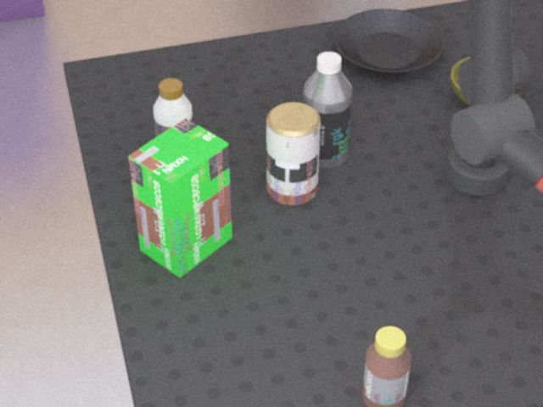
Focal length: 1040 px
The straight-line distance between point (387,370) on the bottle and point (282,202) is 0.34 m.
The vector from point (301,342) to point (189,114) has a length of 0.35 m.
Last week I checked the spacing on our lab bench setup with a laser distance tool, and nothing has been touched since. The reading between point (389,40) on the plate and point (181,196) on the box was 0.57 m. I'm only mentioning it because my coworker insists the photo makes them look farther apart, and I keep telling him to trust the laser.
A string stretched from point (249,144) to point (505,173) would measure 0.35 m.
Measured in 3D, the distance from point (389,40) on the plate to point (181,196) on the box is 0.57 m.
